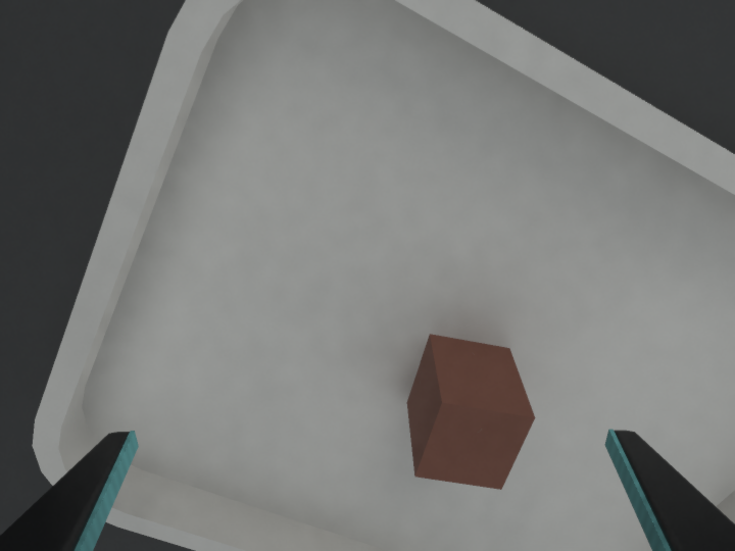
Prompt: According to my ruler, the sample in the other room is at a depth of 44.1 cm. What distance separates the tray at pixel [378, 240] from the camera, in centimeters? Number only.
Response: 13.3

